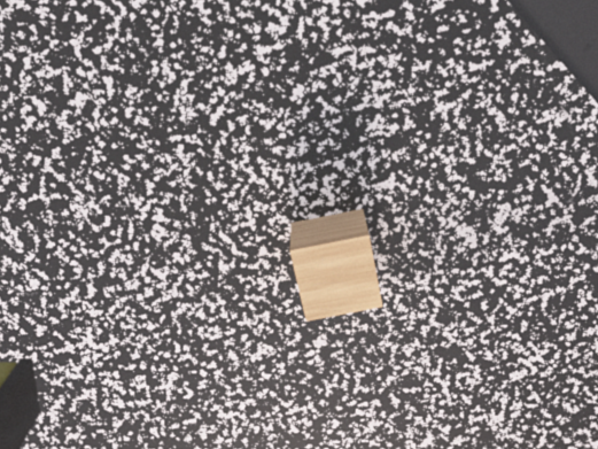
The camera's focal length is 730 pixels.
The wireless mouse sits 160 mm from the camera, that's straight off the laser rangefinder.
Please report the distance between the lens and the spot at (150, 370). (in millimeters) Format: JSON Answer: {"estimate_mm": 204}
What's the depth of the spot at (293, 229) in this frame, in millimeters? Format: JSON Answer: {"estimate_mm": 184}
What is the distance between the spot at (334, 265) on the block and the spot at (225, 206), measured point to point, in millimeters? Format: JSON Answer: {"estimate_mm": 34}
